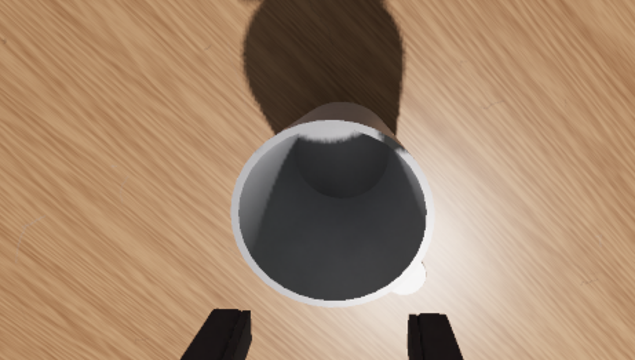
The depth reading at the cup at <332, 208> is 292 mm.
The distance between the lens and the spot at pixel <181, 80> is 292 mm.
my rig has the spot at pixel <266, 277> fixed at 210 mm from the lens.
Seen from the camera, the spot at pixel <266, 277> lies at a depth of 210 mm.
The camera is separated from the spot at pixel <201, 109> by 271 mm.
